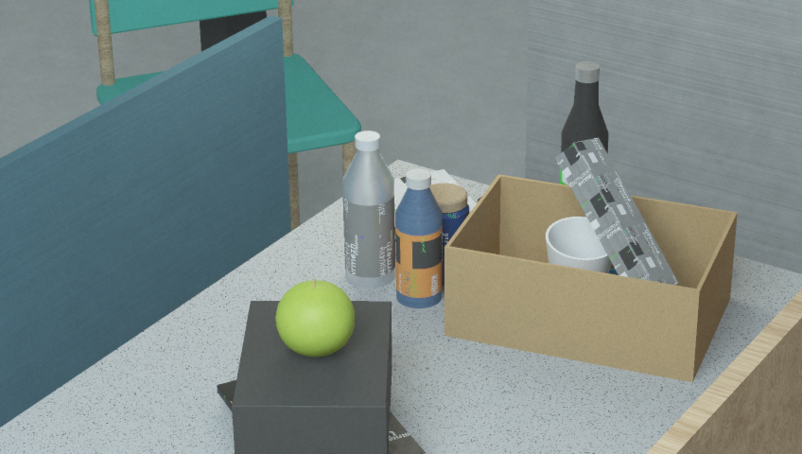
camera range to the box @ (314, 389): 197cm.
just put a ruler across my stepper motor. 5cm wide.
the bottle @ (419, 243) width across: 6cm.
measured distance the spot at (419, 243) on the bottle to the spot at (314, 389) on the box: 37cm.
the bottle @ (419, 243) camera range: 228cm.
